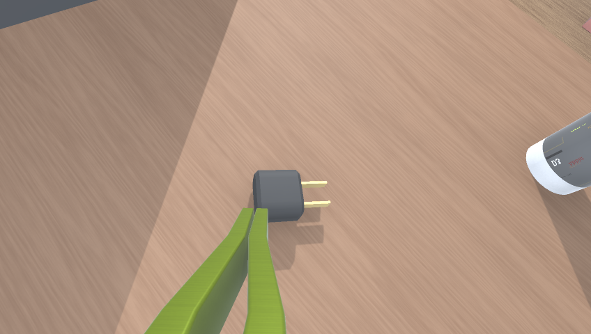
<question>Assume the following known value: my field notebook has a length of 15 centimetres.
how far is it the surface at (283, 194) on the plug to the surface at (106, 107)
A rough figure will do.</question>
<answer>12 centimetres.</answer>
